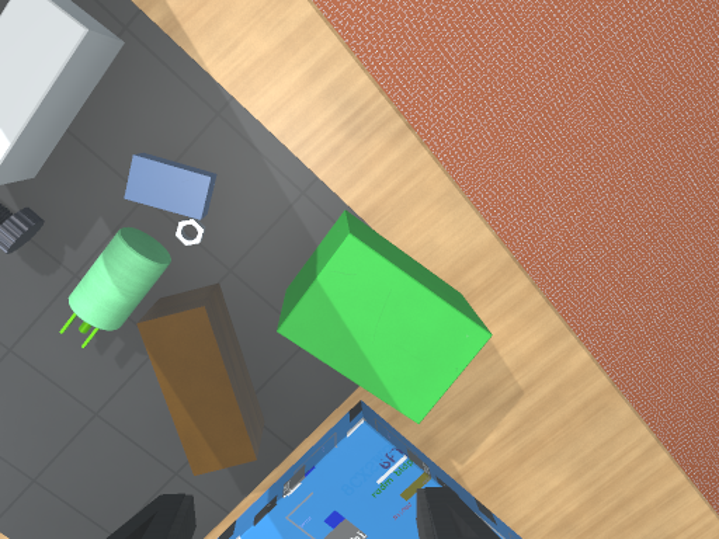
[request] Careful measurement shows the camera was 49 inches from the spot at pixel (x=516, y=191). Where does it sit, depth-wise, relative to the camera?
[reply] 49 inches
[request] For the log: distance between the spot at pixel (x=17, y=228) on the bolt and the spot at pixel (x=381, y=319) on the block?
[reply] 7 inches
